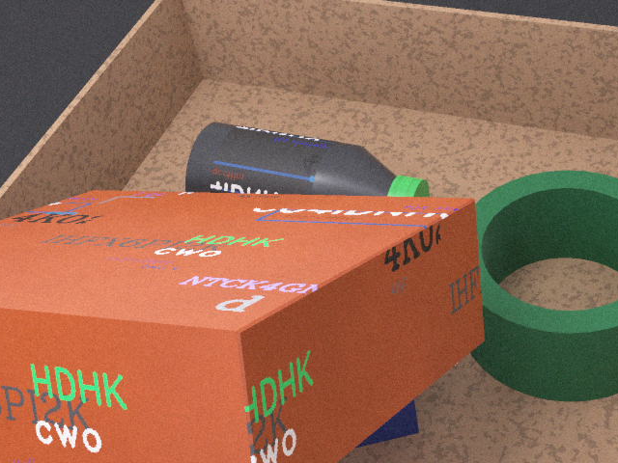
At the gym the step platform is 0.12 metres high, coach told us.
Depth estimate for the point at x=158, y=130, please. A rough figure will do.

0.69 metres

